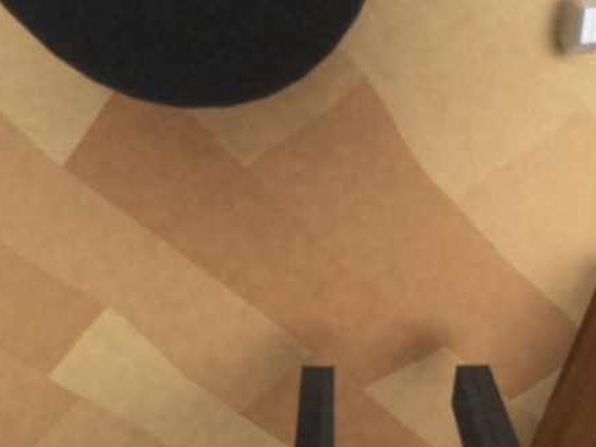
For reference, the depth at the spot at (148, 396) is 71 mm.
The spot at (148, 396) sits 71 mm from the camera.
